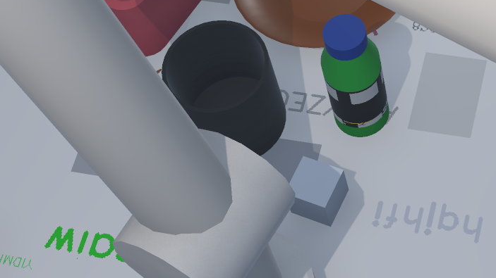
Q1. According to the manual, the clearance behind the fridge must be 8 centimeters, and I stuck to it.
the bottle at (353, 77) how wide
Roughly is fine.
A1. about 4 centimeters

